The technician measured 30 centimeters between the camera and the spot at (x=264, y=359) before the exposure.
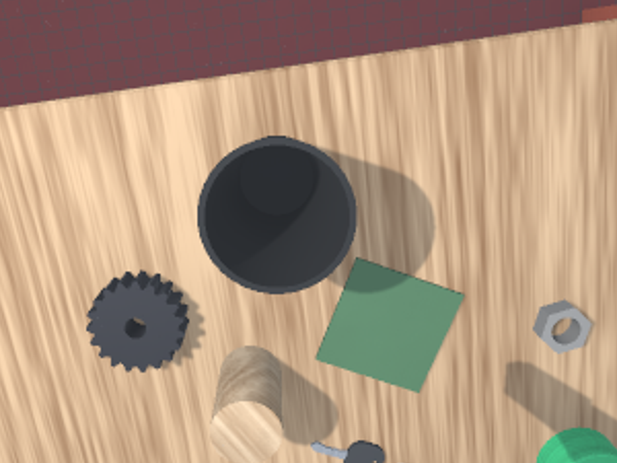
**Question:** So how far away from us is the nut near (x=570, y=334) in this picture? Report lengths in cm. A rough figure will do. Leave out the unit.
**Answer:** 31

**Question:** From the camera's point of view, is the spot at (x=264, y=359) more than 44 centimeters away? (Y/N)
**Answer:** N

